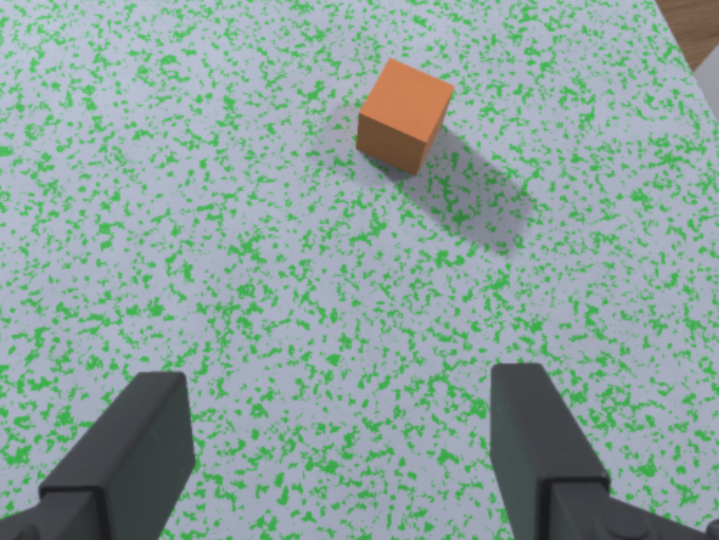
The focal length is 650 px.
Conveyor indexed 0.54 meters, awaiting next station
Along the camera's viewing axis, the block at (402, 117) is 0.34 meters out.
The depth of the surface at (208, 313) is 0.34 meters.
